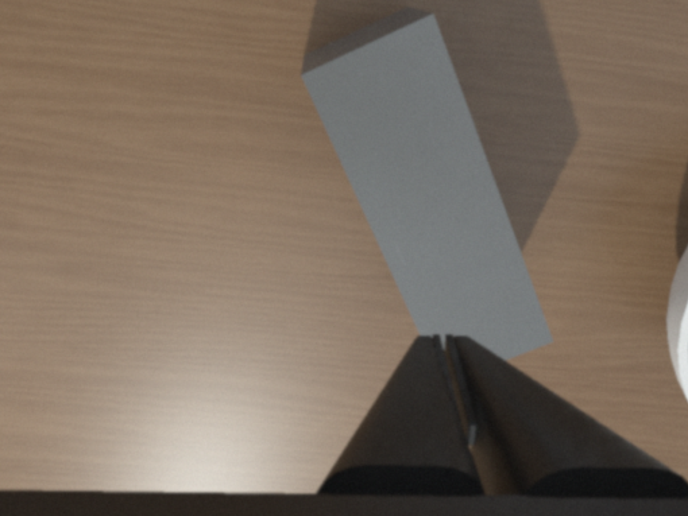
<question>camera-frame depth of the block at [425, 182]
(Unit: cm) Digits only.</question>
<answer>16.7</answer>
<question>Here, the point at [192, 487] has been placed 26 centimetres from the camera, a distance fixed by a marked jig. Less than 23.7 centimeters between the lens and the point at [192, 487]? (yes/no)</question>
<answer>No</answer>
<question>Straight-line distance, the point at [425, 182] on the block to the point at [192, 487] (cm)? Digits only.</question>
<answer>16.8</answer>
